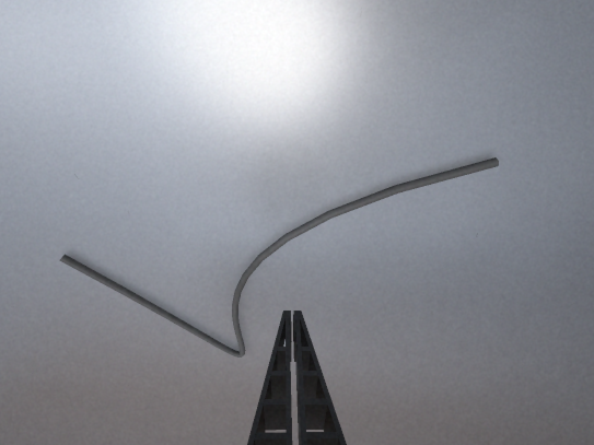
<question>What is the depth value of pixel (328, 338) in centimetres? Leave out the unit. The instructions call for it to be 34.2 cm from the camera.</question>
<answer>20.3</answer>
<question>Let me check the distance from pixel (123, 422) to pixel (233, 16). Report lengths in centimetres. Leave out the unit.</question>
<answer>33.3</answer>
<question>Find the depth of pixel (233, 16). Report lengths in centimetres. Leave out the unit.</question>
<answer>9.3</answer>
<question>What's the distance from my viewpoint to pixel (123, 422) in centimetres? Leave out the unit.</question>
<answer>27.3</answer>
